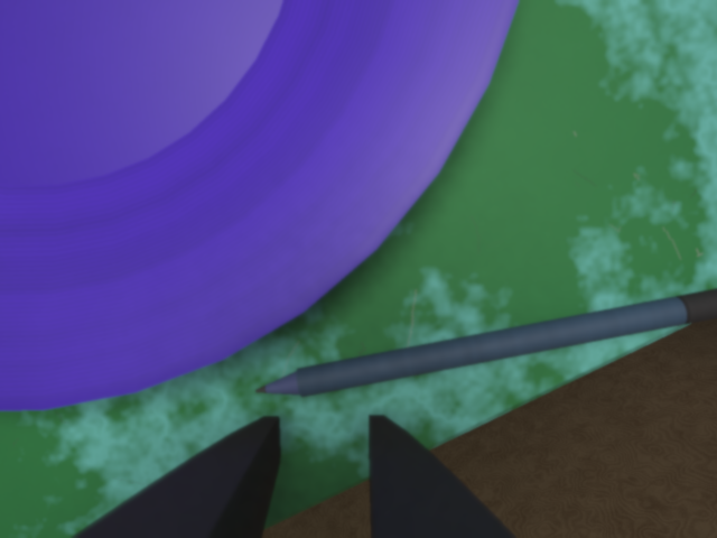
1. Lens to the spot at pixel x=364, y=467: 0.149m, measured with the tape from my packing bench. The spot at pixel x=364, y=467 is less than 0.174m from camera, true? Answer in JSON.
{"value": true}
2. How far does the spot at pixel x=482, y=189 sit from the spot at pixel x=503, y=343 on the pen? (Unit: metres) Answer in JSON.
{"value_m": 0.044}
